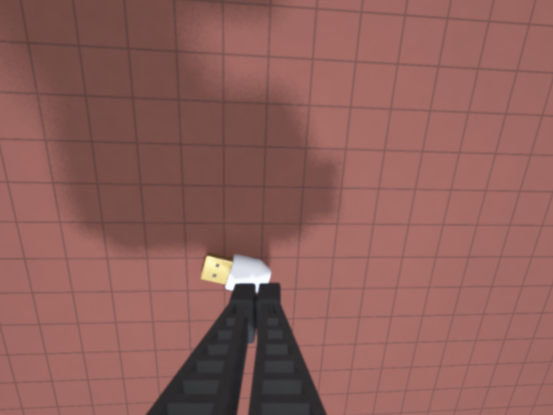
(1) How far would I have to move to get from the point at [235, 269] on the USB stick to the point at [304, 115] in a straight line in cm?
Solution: 7.4 cm
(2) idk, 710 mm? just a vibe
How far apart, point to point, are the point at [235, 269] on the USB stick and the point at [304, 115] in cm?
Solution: 7.4 cm
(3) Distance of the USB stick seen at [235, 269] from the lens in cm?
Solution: 15.4 cm
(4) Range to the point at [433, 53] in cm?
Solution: 14 cm
